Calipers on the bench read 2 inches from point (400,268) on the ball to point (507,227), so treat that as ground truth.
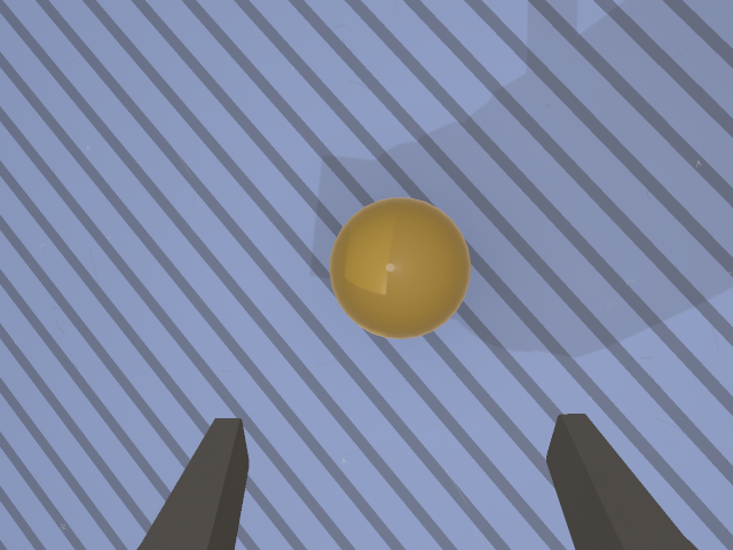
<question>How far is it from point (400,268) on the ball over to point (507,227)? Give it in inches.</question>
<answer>2 inches</answer>
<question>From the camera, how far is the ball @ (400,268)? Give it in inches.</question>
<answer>approx. 5.2 inches</answer>
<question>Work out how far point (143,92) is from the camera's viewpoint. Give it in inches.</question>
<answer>approx. 7.4 inches</answer>
